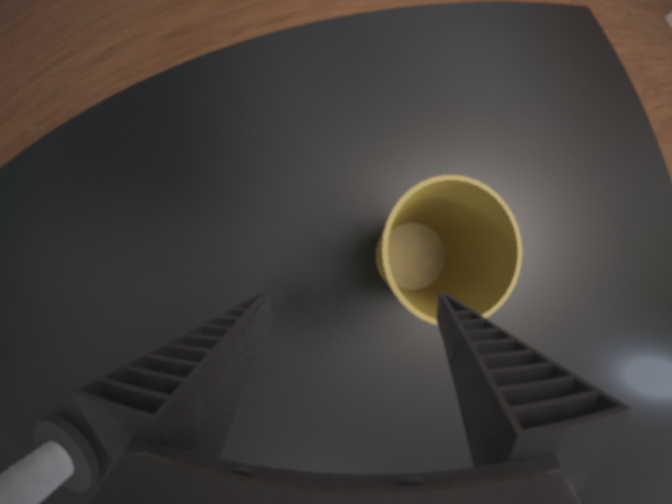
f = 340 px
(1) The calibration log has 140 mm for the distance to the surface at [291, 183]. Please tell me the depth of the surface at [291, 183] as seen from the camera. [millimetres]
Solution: 140 mm.
